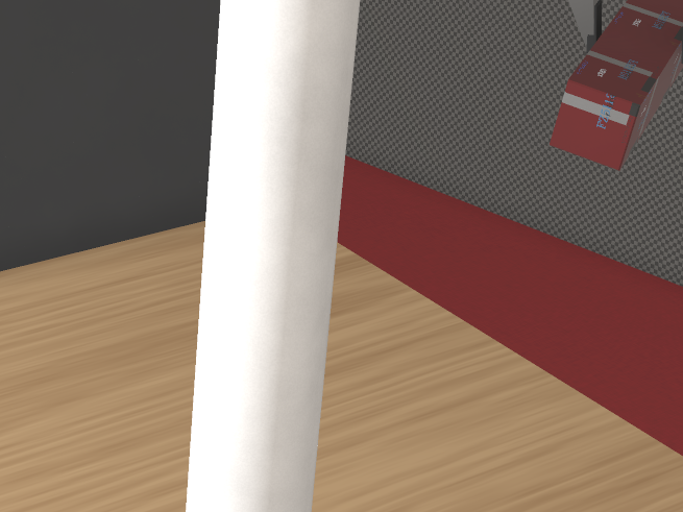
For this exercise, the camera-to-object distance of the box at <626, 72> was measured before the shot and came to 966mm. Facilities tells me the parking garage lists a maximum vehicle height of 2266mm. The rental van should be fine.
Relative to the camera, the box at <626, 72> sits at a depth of 966mm.
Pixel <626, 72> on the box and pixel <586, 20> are 74mm apart.
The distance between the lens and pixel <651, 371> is 3070mm.
